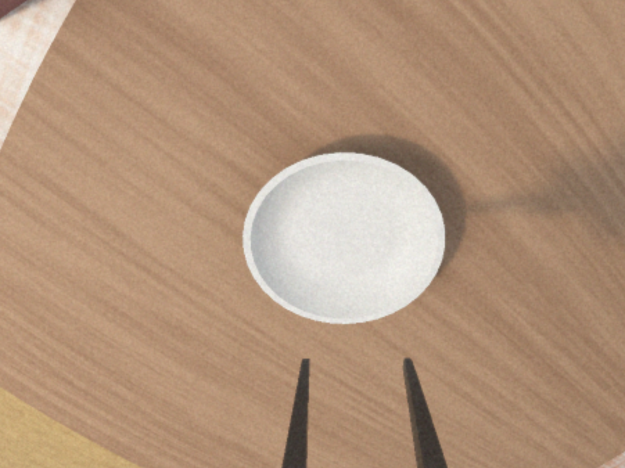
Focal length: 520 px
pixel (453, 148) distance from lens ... 20 cm.
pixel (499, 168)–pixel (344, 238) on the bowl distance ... 7 cm.
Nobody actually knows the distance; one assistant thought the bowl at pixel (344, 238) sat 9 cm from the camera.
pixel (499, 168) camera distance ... 20 cm.
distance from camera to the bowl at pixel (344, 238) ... 22 cm.
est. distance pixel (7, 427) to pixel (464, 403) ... 213 cm.
